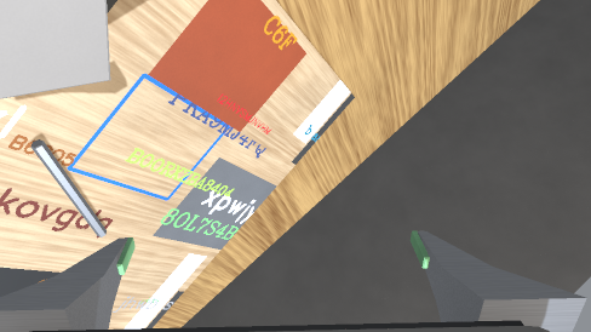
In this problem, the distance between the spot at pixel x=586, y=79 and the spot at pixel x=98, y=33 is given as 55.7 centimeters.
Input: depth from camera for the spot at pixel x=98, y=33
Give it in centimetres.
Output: about 13.1 cm
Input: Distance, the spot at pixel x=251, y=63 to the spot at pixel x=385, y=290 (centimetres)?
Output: about 34 cm
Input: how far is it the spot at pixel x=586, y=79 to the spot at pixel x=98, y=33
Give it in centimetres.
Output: 55.7 cm
